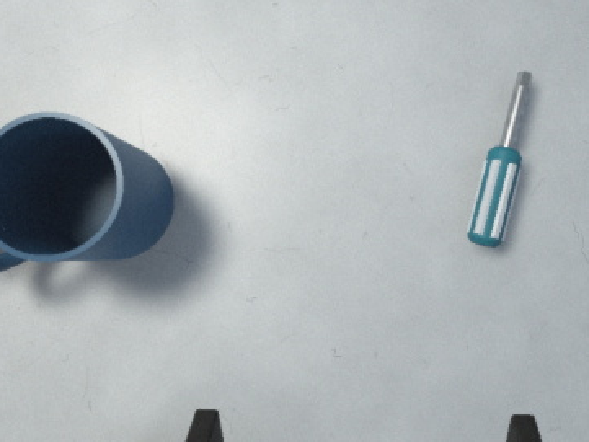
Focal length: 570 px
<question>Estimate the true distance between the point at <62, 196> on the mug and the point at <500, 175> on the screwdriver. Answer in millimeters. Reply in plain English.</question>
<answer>approx 271 mm</answer>
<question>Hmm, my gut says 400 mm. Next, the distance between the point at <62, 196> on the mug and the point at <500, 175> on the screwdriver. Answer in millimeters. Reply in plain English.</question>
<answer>approx 271 mm</answer>
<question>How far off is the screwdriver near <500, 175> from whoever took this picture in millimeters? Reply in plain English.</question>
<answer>Roughly 334 mm from the viewpoint.</answer>
